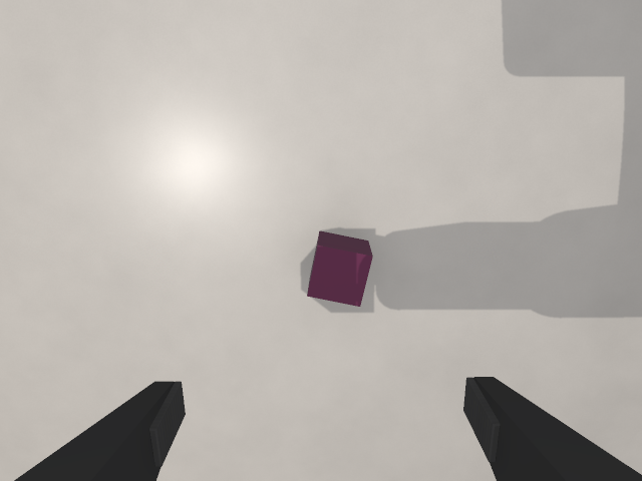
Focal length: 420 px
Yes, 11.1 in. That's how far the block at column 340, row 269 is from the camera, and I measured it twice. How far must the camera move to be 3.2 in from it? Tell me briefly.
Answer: That would be 7.9 in.
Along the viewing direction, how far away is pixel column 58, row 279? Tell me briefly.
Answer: The camera is 13 in from pixel column 58, row 279.
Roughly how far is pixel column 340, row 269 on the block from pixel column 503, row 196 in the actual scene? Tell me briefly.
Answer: 5.1 in
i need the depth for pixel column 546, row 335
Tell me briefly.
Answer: That's 13.1 in.
